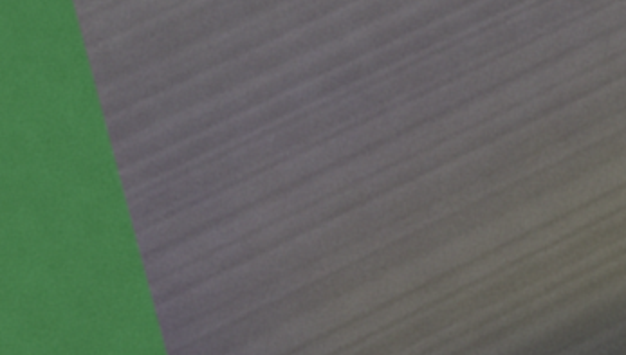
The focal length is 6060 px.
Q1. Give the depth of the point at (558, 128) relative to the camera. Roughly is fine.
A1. 35 inches.

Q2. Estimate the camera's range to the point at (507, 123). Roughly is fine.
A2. 35 inches.

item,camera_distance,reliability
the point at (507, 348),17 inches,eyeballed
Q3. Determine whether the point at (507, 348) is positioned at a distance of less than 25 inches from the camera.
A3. No.

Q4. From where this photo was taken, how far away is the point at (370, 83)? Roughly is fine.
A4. 35 inches.

